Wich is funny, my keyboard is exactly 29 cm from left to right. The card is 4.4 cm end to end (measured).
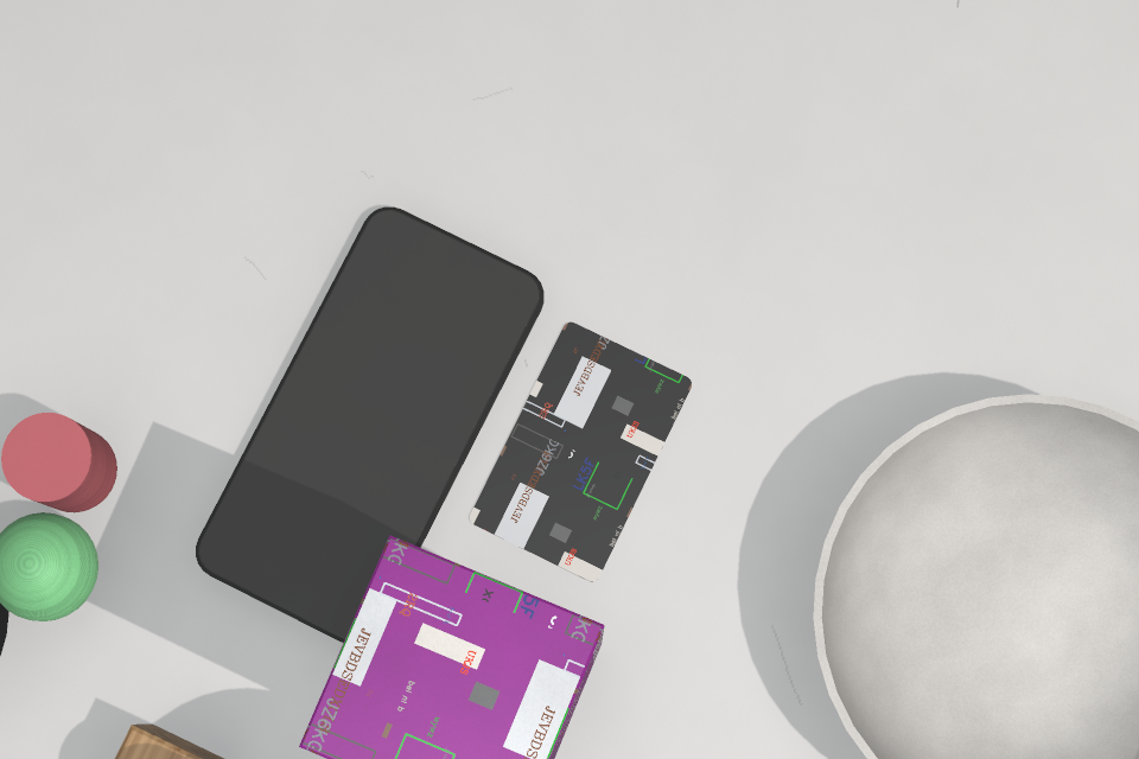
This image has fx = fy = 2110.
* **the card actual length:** 4.4 cm
